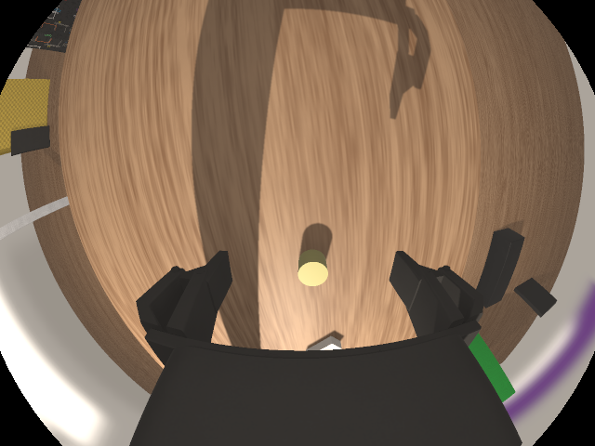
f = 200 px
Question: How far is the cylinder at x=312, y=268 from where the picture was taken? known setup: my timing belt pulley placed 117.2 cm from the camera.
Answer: 19.2 cm

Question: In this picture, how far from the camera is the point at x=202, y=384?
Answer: 3.5 cm

